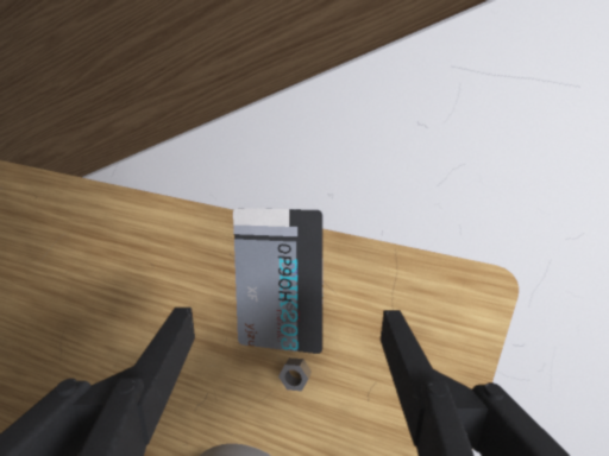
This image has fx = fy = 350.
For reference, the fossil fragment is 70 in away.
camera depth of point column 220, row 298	8.7 in
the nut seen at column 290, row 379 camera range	8.4 in
